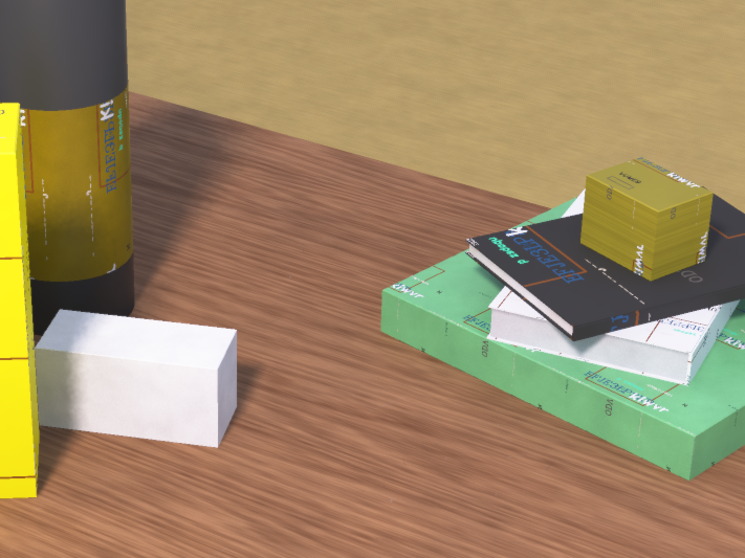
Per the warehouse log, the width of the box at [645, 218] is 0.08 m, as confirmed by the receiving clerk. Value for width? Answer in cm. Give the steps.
Actual span = 8.0 cm, as given
Answer: 8.0 cm
